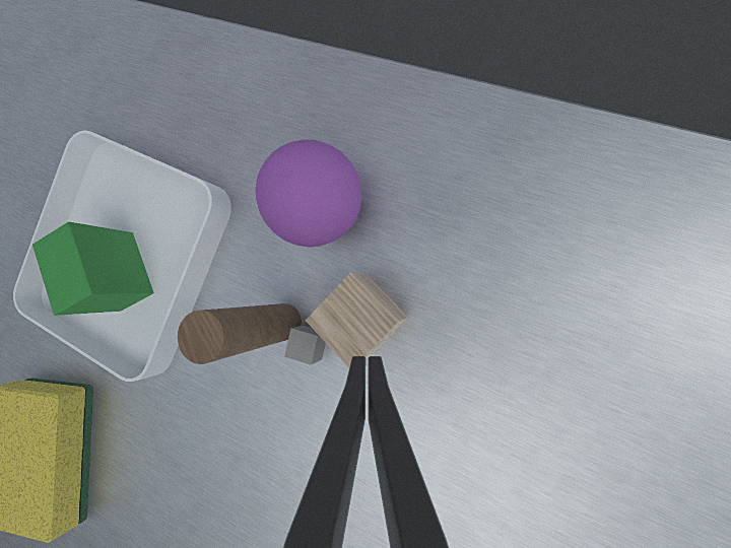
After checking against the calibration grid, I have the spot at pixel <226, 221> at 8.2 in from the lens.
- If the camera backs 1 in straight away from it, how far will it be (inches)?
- 9.2 in
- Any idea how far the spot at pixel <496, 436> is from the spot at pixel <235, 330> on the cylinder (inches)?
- 4.9 in
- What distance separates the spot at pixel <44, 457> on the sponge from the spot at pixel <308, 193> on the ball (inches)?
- 8.3 in
